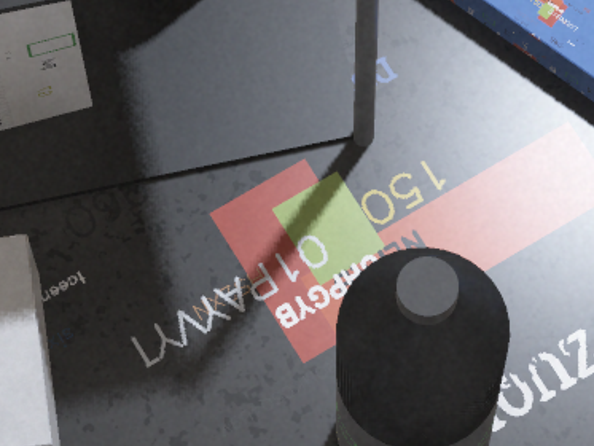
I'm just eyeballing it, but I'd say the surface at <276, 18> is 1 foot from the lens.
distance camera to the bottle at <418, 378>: 5.2 feet
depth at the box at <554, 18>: 6.1 feet
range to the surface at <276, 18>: 6.3 feet
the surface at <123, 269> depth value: 6.1 feet
